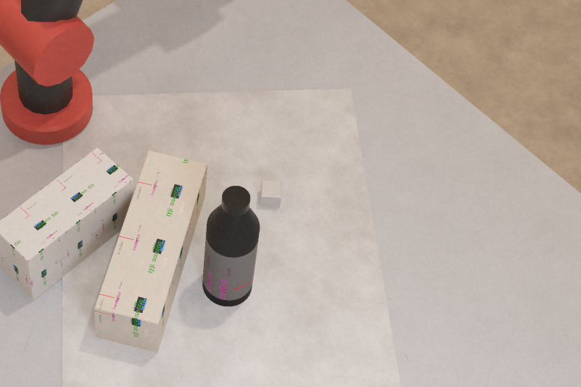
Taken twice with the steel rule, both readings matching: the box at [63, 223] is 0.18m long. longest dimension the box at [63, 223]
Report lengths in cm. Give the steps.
Actual span: about 18.0 cm (from the question)
Answer: 18.0 cm
